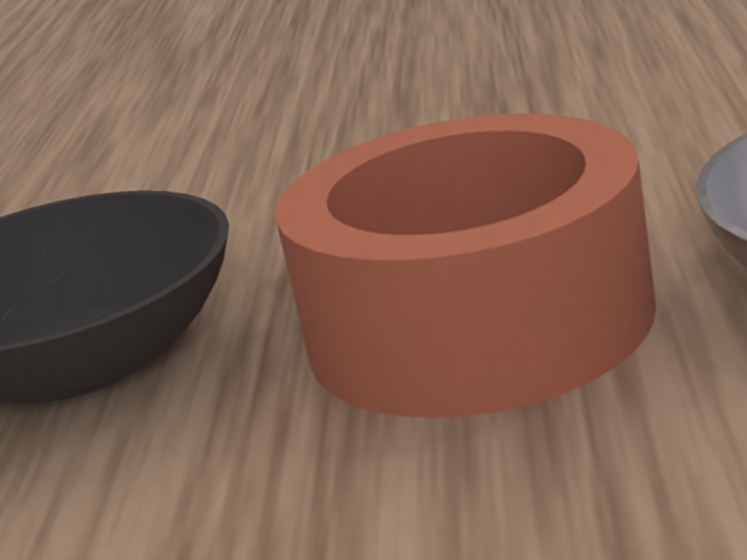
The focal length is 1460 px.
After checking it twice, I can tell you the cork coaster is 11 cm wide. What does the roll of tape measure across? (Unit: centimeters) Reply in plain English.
Approximately 10.1 cm.

